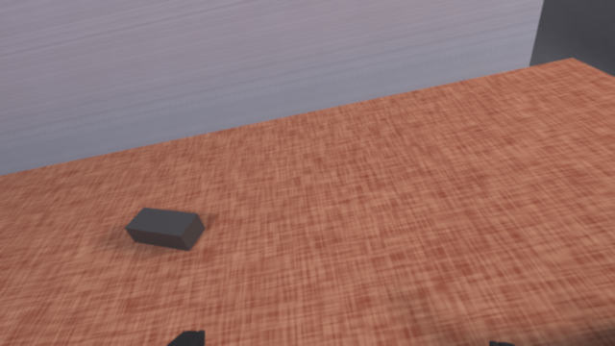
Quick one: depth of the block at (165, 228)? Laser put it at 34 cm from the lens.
34 cm
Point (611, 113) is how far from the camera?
39.2 cm
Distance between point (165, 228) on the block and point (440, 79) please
54.3 cm
